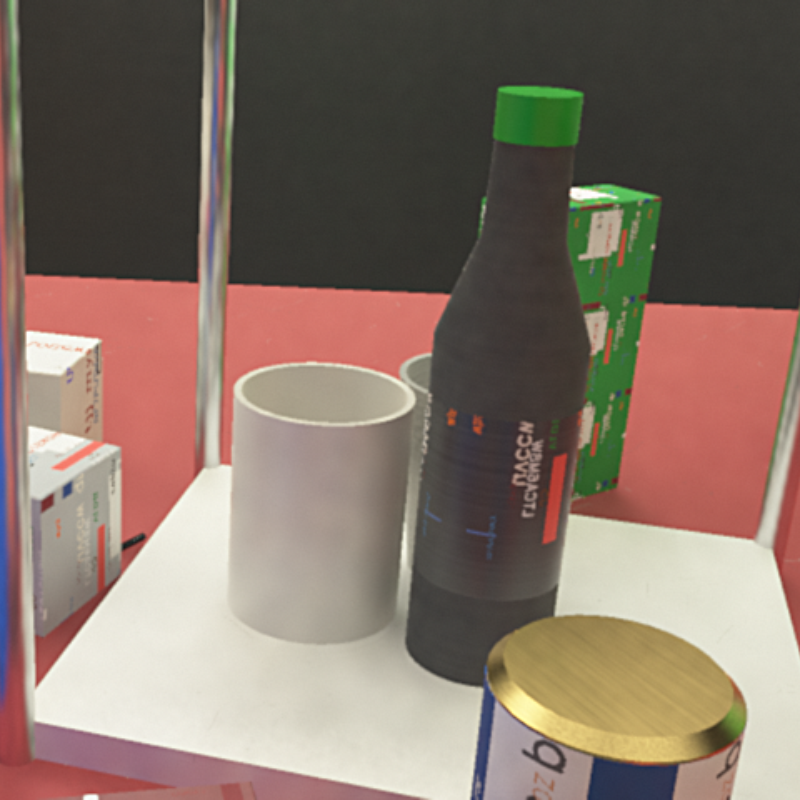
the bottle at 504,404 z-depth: 47.1 cm
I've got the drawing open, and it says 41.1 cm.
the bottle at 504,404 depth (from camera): 41.1 cm
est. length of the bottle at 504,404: 20.4 cm
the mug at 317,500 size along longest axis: 10.9 cm
